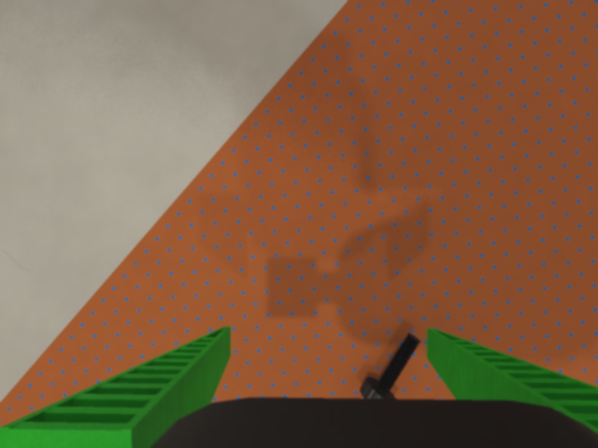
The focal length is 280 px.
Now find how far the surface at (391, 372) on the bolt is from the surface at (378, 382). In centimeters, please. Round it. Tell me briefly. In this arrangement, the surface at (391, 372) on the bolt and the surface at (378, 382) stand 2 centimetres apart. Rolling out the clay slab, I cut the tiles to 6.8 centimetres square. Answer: It's 2 centimetres, as stated.
